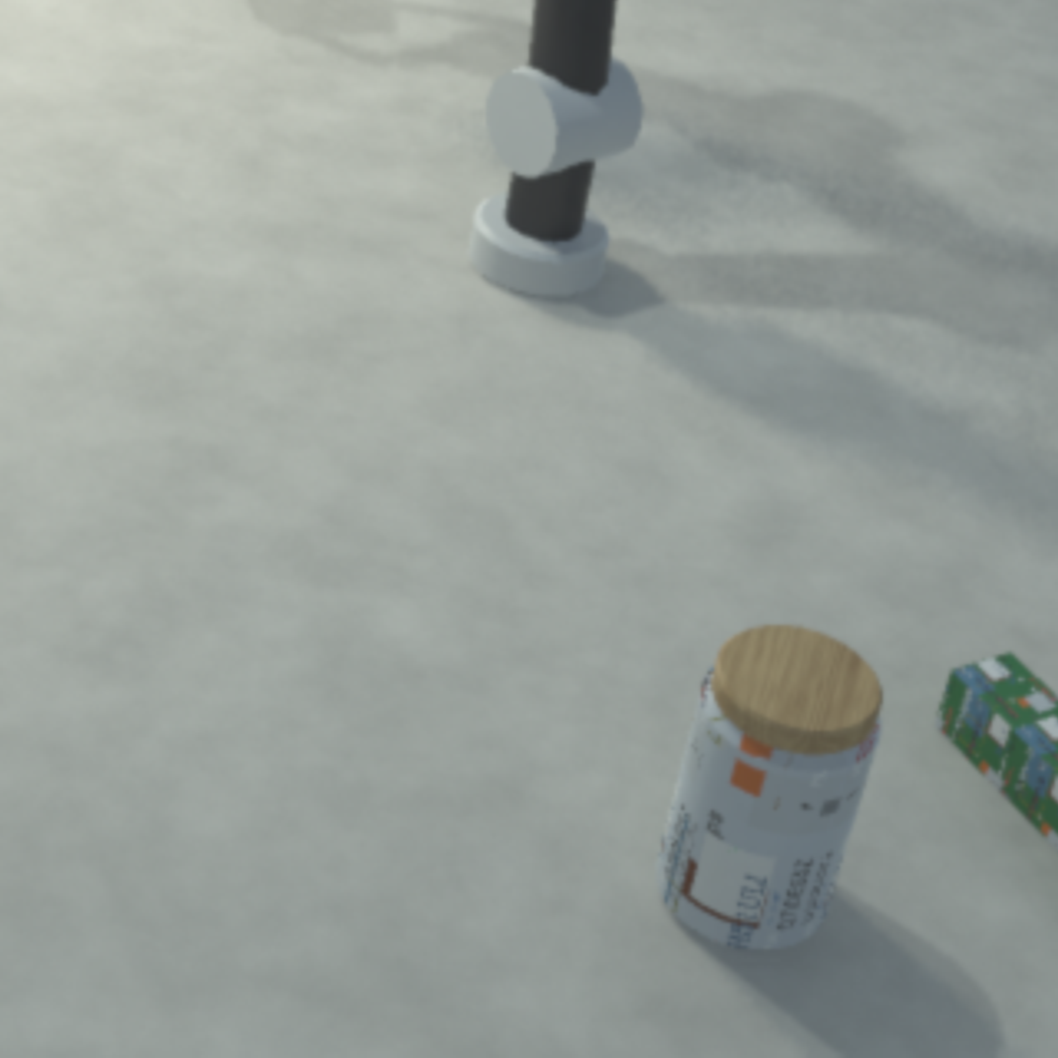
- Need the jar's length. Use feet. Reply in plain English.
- About 0.5 feet, I think.
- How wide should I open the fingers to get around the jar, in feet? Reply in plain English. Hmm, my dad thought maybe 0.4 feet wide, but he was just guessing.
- roughly 0.3 feet
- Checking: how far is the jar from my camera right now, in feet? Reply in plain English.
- About 4 feet from the camera.
